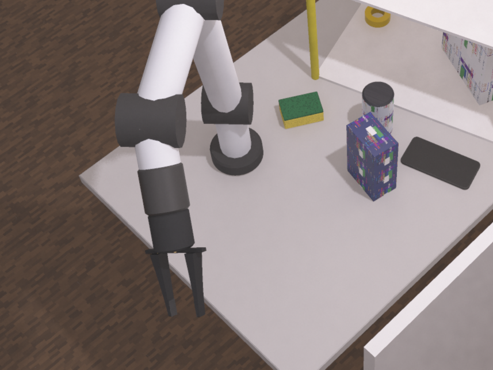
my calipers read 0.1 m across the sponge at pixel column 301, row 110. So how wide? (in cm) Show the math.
Real span = 10.0 cm (your figure)
No estimate is needed, so the answer is 10.0 cm.
